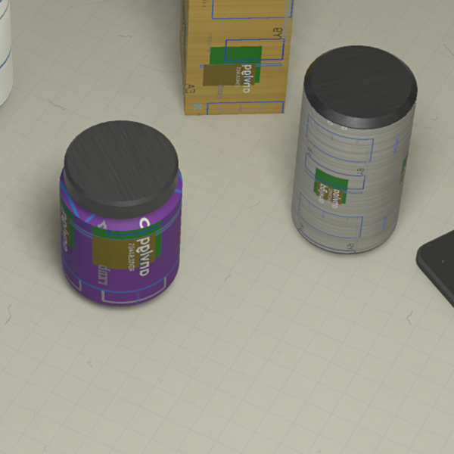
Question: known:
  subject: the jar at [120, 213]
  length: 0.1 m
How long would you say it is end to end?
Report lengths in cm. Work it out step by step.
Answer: Real span ~ 10.0 cm (given)
There's nothing to calculate: the length is 10.0 cm.
